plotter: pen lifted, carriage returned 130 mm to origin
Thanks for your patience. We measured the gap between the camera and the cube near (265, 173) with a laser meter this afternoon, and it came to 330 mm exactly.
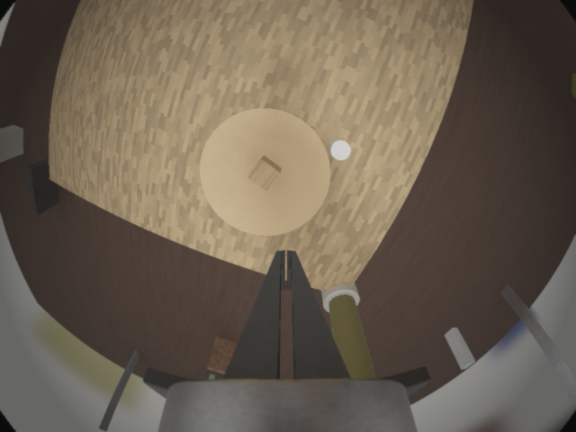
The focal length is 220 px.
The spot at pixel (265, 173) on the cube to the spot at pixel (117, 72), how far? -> around 399 mm
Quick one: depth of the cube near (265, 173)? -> 330 mm
